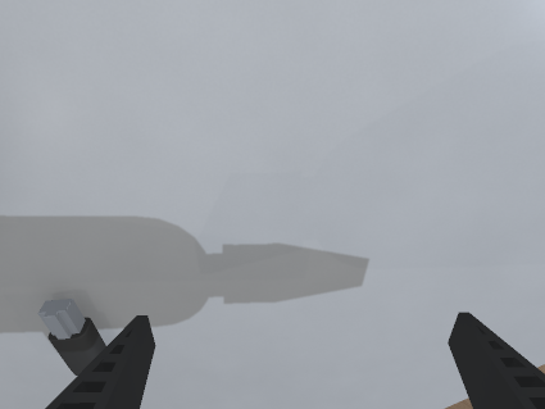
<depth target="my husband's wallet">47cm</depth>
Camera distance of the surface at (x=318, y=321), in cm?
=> 17.5cm
